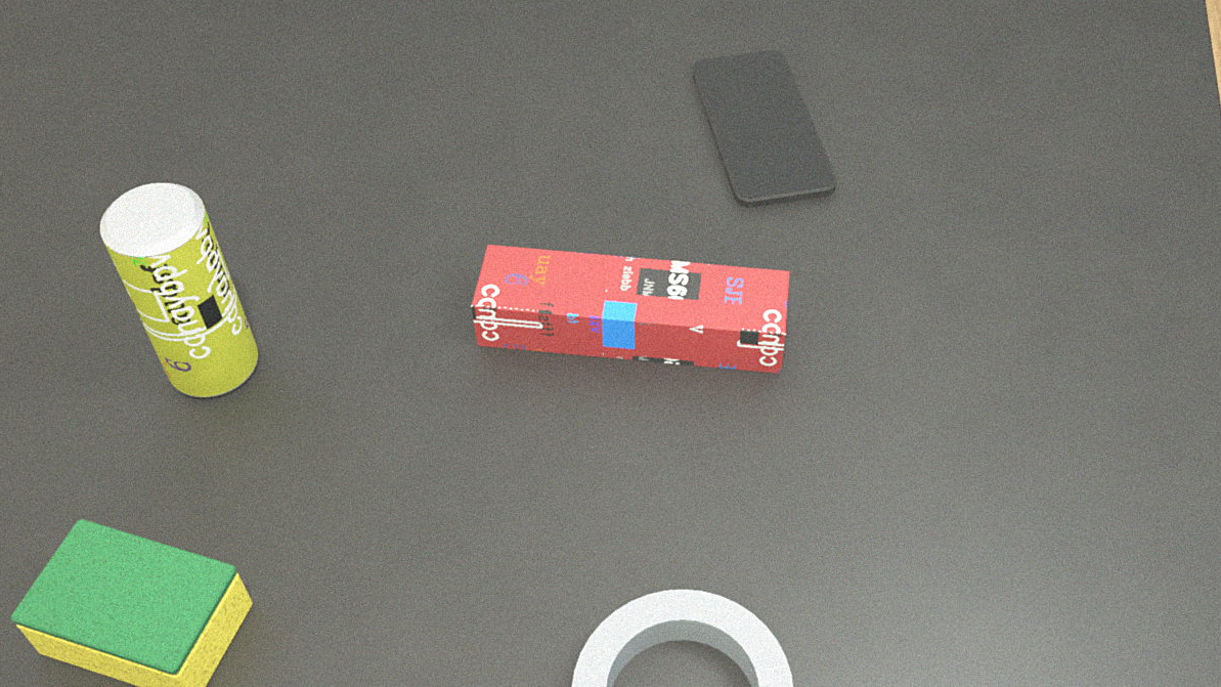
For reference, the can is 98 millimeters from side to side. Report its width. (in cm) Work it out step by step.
True size ≈ 9.8 cm (given)
There's nothing to calculate: the width is 9.8 cm.
